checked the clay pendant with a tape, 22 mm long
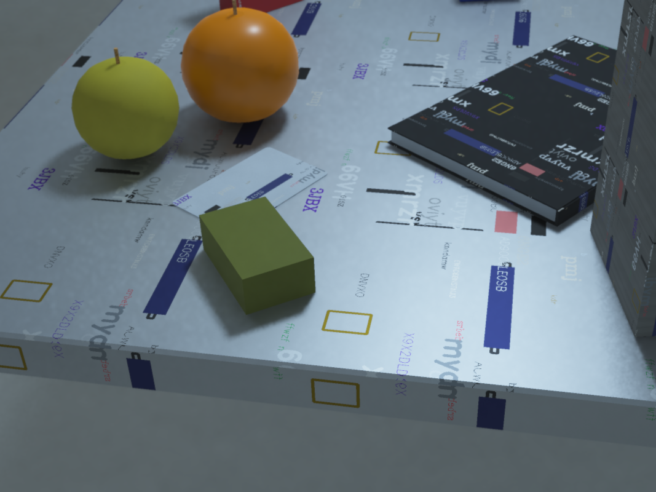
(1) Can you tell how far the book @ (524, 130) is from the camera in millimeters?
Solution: approx. 634 mm
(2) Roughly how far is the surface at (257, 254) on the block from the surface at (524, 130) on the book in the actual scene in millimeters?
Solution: approx. 218 mm
